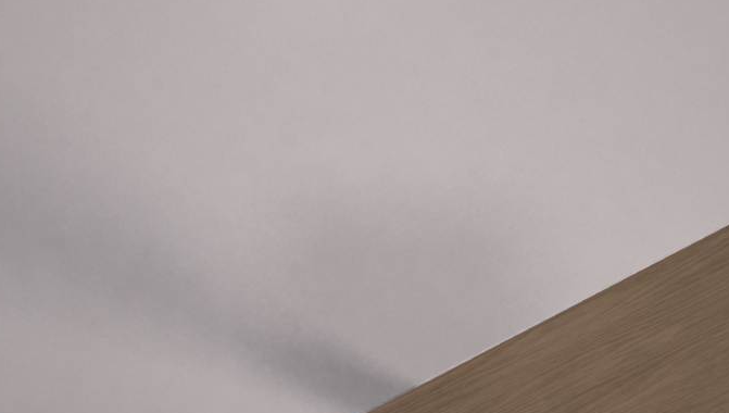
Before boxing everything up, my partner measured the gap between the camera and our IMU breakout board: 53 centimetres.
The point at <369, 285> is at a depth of 11.8 centimetres.
